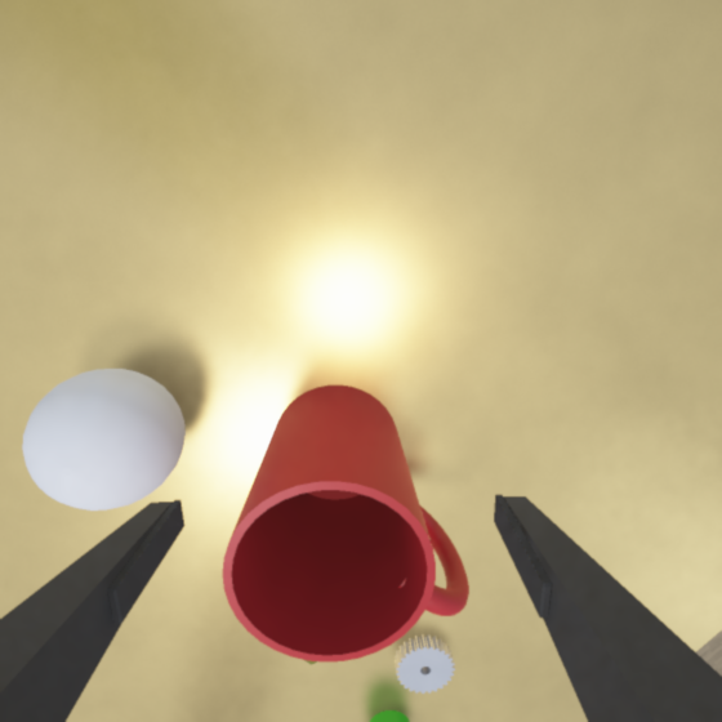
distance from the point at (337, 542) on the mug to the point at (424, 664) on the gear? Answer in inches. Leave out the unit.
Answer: 5.3
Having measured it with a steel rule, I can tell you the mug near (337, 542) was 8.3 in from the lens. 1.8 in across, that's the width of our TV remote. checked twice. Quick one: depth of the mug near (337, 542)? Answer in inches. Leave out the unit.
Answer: 8.3
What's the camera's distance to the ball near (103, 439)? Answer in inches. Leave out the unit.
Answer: 6.8
